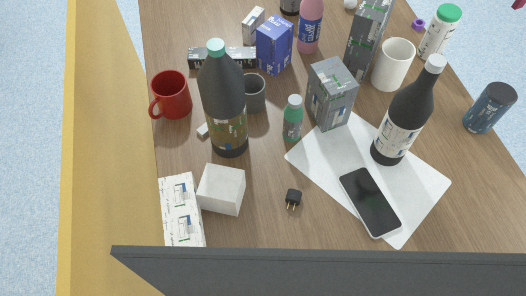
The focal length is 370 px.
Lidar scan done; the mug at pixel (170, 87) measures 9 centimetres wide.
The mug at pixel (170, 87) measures 9 centimetres across.
